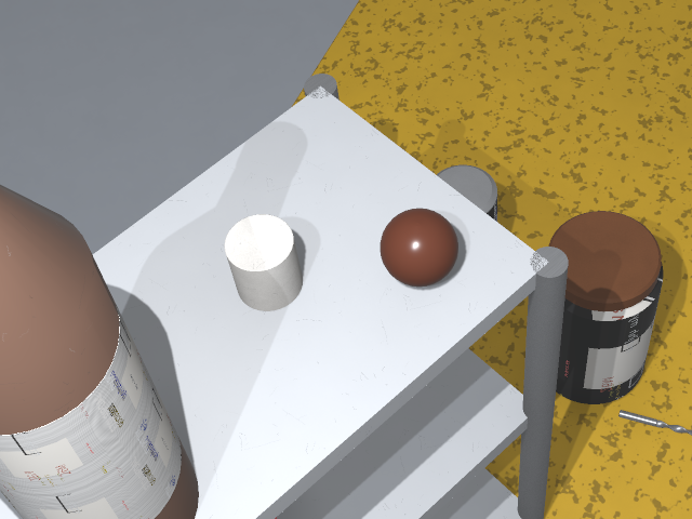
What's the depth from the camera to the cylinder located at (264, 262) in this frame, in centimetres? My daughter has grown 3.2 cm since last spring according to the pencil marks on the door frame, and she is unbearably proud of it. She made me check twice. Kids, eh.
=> That's 59.9 cm.
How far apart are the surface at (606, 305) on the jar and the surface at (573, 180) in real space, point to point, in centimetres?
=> ~26.6 cm
